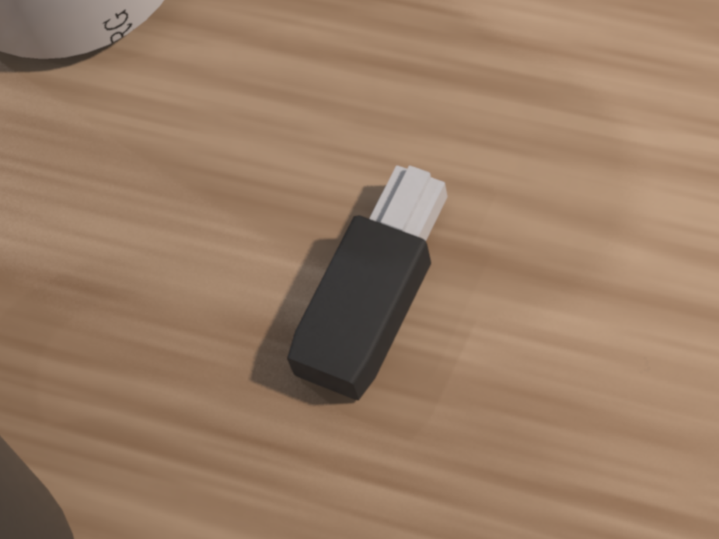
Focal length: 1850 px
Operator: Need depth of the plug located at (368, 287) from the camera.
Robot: Approx. 387 mm.
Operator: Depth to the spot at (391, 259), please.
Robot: Approx. 389 mm.
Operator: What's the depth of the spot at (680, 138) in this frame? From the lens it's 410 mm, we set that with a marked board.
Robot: 410 mm.
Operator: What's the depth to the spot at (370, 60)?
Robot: Approx. 429 mm.
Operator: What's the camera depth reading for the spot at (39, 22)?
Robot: Approx. 419 mm.
